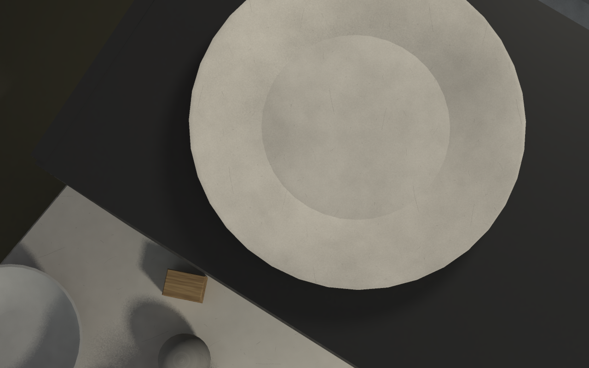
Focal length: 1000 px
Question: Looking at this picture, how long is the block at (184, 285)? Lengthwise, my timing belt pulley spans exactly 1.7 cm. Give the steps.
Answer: Distance ≈ 108.7 cm
Endpoints: (164, 281), (205, 290)
Size in the image = √((205 − 164)² + (290 − 281)²) = 42 px
Physical size = distance × size in the image / focal length = 108.7 × 42 / 1000 = 4.6 cm
